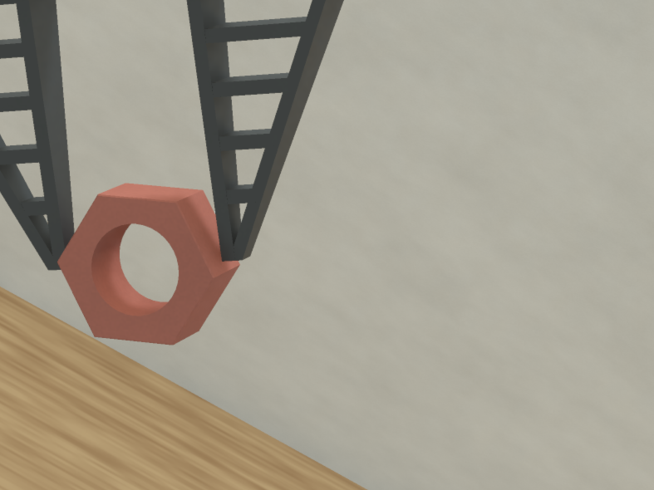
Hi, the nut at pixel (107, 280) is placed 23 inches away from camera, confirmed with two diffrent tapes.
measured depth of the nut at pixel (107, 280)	23 inches
